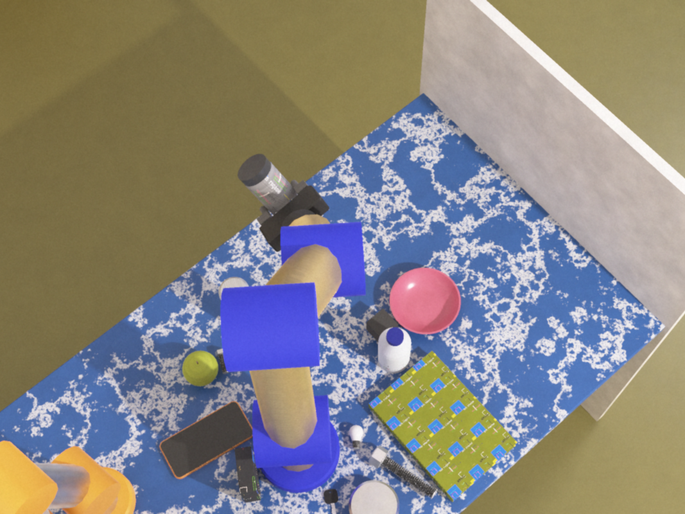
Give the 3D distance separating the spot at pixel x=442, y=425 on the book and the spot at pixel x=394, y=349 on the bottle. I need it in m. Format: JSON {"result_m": 0.16}
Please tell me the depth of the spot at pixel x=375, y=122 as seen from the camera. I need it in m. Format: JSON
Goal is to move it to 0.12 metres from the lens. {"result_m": 2.82}
